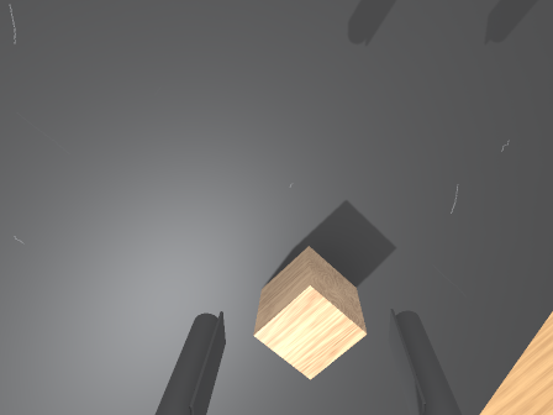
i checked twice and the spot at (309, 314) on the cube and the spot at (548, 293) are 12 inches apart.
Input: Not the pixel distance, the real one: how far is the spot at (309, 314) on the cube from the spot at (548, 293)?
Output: 12 inches
